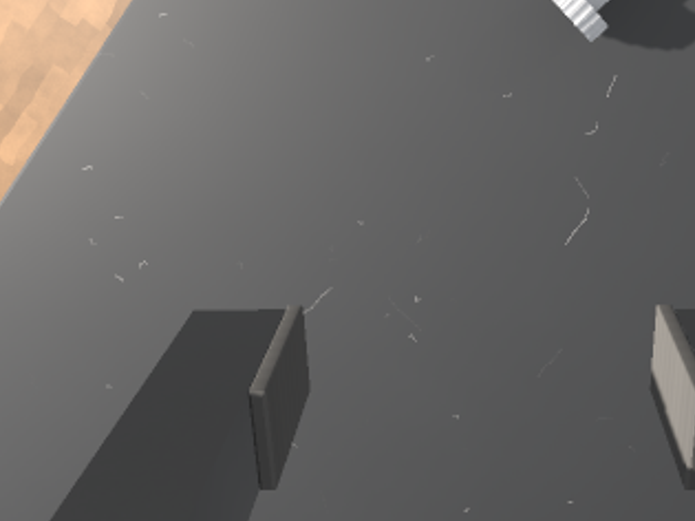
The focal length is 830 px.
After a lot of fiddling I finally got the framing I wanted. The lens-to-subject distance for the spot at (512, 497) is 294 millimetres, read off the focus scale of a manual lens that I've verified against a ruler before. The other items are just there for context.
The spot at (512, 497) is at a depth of 294 millimetres.
